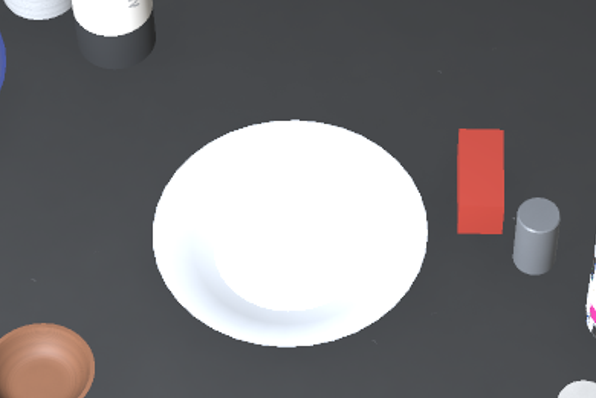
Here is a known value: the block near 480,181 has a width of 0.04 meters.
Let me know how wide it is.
0.04 meters.
